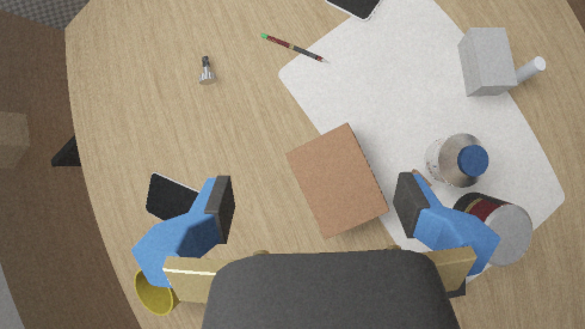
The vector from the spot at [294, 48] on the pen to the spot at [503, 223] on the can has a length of 34.8 centimeters.
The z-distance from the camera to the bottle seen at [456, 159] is 25.5 centimeters.
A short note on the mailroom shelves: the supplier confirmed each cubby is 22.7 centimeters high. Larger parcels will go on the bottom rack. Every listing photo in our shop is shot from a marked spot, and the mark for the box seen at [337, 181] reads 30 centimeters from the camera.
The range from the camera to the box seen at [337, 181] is 30 centimeters.
